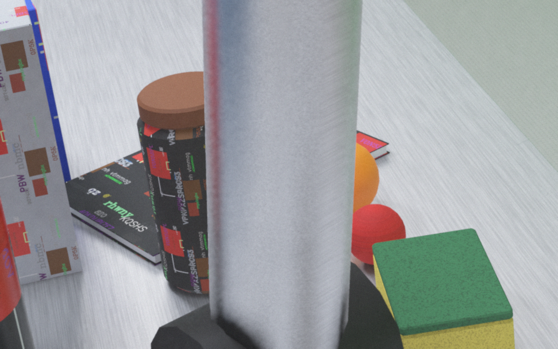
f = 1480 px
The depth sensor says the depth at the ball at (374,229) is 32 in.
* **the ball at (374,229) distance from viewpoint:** 32 in
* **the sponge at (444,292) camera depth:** 29.1 in
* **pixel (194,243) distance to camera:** 31.8 in
